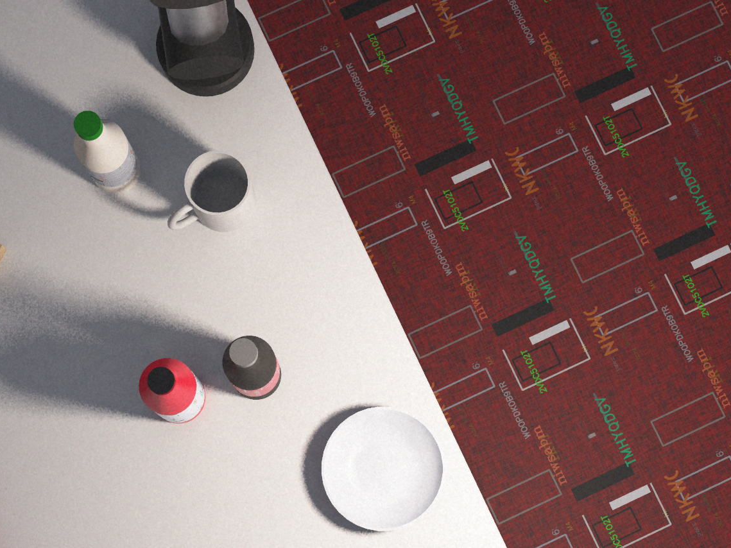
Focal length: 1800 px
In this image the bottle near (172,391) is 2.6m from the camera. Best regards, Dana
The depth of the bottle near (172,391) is 2.6m.
